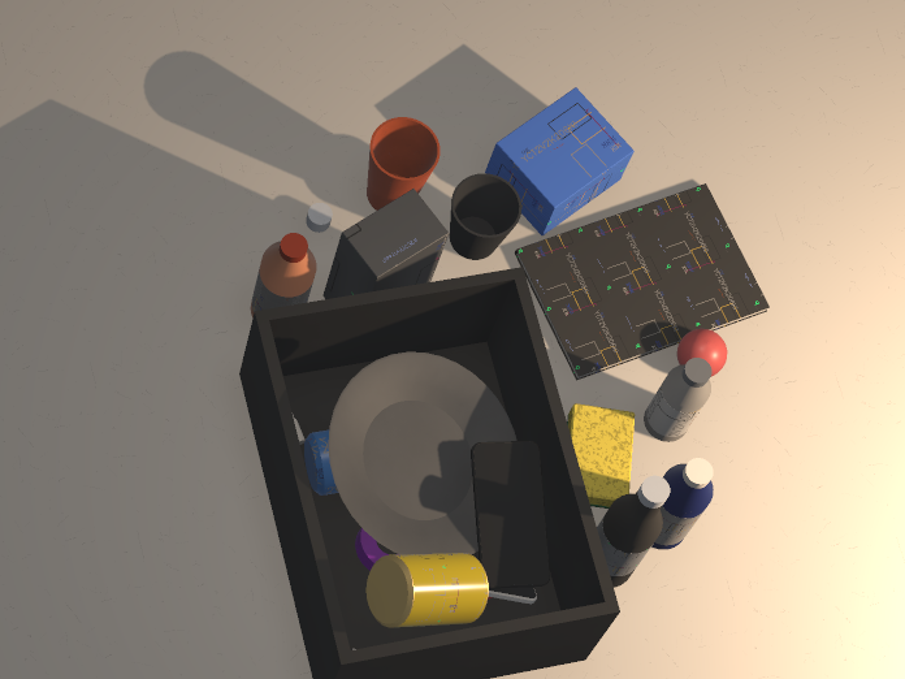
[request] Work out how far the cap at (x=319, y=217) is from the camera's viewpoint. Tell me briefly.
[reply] The camera depth at the cap at (x=319, y=217) is 10.3 feet.
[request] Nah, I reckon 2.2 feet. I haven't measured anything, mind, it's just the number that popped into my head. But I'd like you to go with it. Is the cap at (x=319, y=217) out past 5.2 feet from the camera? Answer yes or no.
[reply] yes
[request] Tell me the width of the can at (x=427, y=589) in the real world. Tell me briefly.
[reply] The true width of the can at (x=427, y=589) is 0.2 feet.
